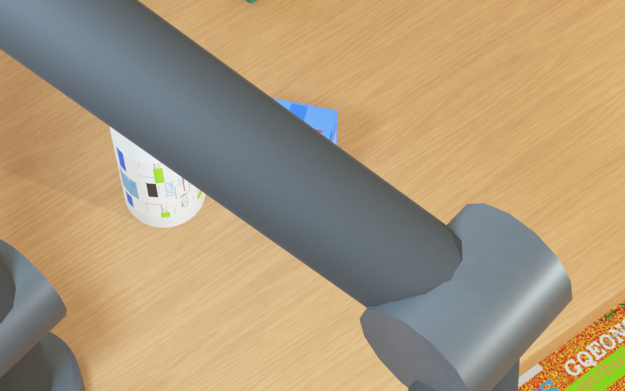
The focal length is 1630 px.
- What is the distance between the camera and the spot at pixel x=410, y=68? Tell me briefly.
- About 1207 millimeters.
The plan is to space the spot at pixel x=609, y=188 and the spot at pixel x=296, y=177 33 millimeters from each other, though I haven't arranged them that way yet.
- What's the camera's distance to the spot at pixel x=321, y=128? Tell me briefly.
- Roughly 1078 millimeters.
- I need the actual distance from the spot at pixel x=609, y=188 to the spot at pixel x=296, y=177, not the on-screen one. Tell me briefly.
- Looks like 545 millimeters.
